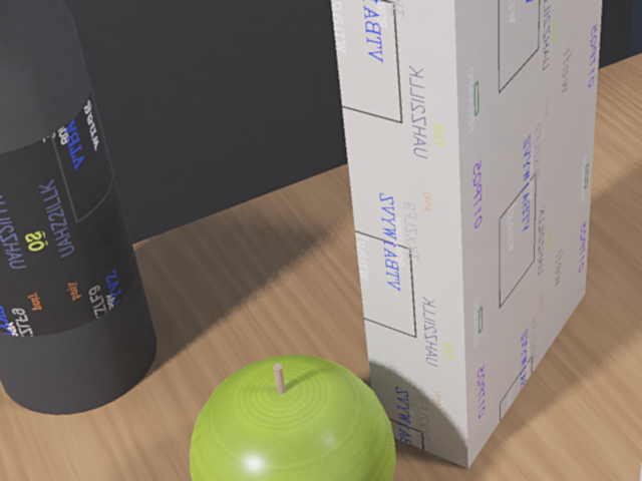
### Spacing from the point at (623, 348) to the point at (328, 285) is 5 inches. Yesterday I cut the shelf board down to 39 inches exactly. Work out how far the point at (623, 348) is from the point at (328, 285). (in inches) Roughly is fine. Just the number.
5

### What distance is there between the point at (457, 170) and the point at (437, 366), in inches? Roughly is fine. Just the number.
3

